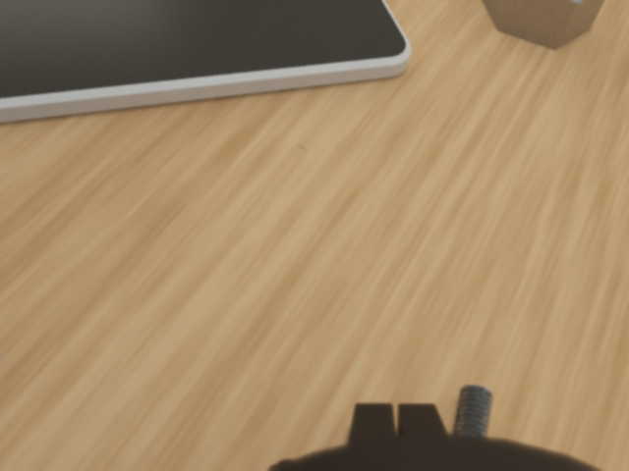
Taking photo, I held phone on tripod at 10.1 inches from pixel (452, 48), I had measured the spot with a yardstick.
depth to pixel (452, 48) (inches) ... 10.1
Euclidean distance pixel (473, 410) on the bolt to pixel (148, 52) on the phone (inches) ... 5.4
